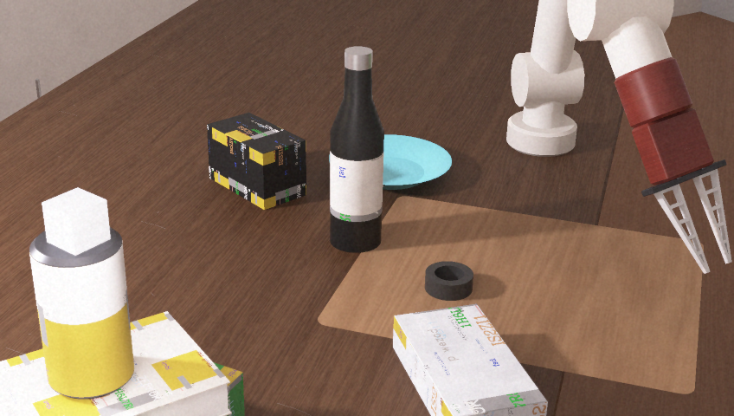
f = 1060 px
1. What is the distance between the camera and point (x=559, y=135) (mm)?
Estimated at 1457 millimeters.
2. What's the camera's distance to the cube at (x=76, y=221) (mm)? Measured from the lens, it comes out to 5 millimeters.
Roughly 747 millimeters. The 5 millimeters figure must have the wrong number or unit.
